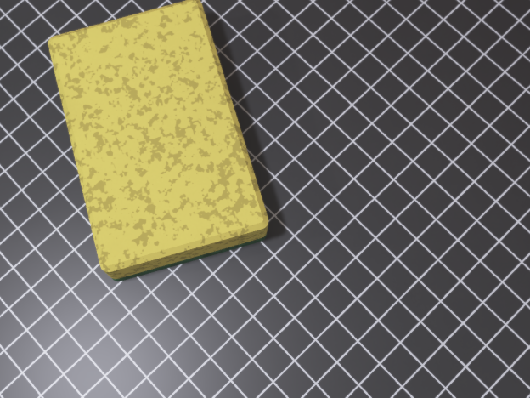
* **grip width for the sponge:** 6.2 centimeters
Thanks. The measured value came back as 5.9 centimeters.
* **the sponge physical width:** 5.9 centimeters
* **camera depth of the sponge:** 27.8 centimeters
